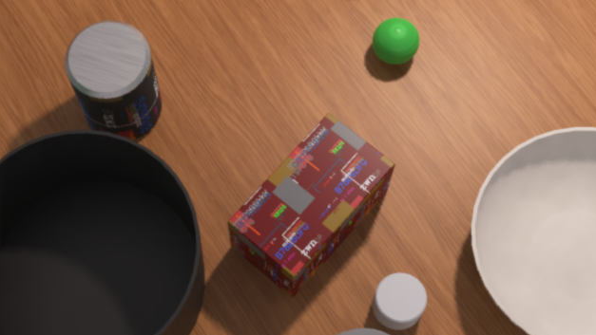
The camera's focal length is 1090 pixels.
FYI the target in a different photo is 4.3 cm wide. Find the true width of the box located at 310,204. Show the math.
Depth ≈ 92.2 cm
Endpoints: (275, 171), (347, 235)
Size in pixels = √((347 − 275)² + (235 − 171)²) = 96 px
True size = depth × size in pixels ÷ focal length = 92.2 × 96 ÷ 1090 = 8.1 cm
